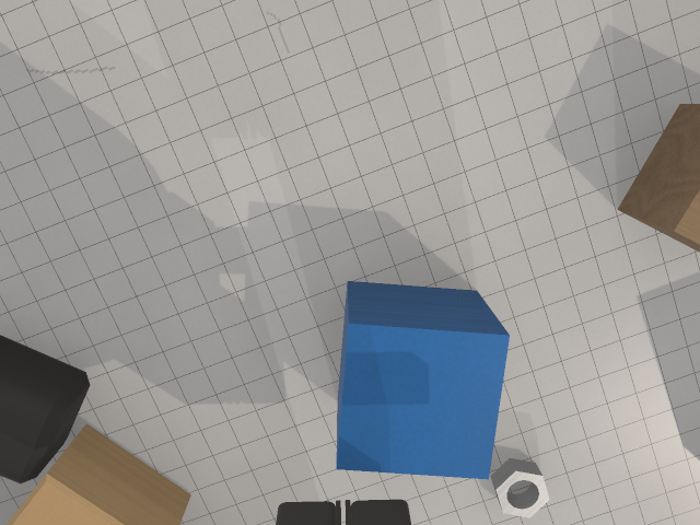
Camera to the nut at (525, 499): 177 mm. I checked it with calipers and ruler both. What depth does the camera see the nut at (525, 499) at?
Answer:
177 mm
